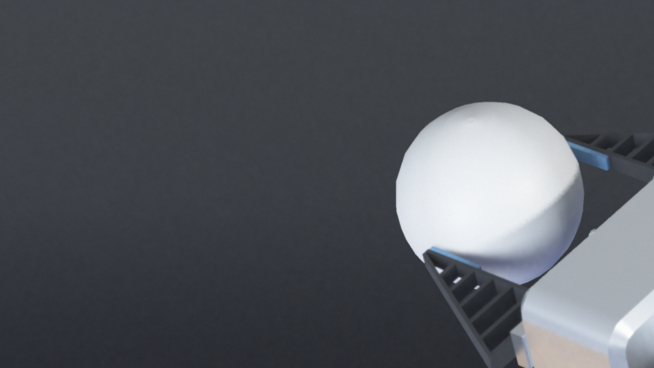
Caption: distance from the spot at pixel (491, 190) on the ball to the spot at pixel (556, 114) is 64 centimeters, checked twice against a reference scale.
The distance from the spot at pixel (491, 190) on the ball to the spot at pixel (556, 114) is 64 centimeters.
